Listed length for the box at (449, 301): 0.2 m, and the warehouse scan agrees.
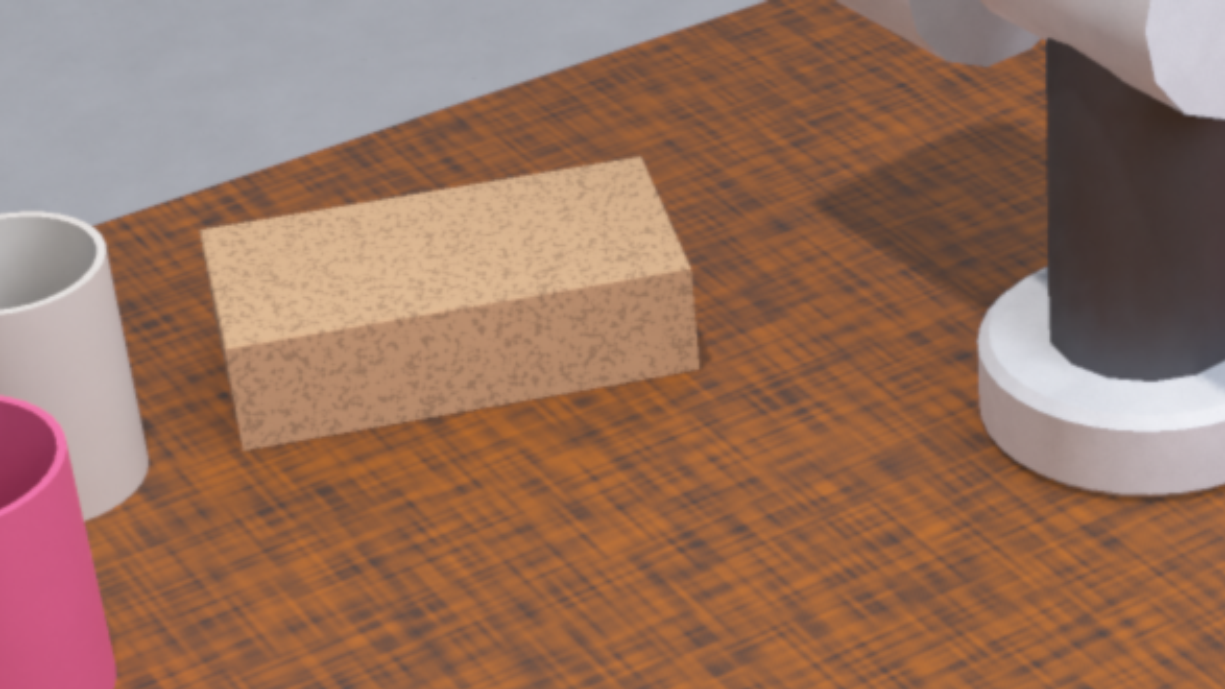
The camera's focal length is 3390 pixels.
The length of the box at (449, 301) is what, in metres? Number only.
0.2
